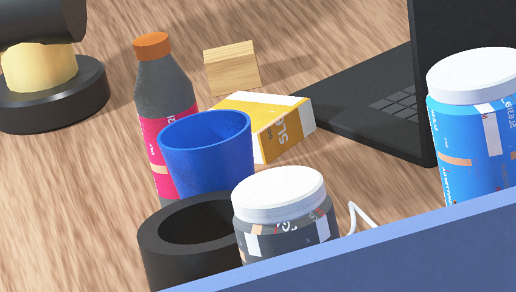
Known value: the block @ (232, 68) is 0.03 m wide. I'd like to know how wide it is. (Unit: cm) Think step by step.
Physical size ≈ 3.0 cm (as stated)
There's nothing to calculate: the width is 3.0 cm.
